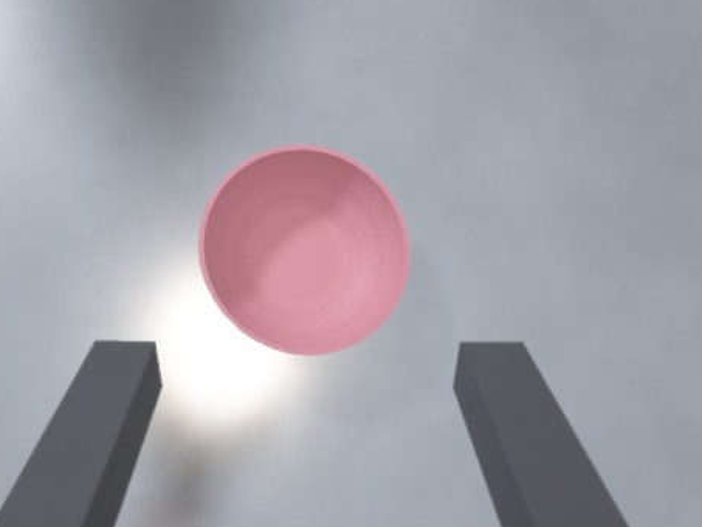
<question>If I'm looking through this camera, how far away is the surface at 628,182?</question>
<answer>The surface at 628,182 has a depth from the camera of 41 cm.</answer>
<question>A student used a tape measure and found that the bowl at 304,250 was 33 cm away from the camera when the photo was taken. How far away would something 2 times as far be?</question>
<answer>Going by the figure you gave, it's 66 cm.</answer>
